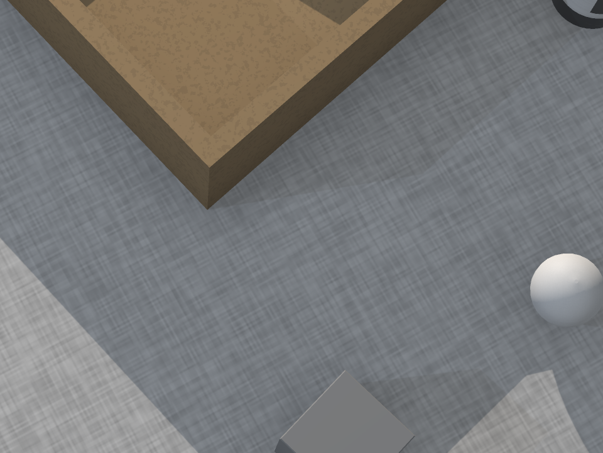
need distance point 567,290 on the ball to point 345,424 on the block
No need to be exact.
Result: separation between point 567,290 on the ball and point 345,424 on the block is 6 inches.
6 inches
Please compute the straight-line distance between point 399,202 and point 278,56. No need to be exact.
5 inches
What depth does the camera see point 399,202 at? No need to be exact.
37 inches
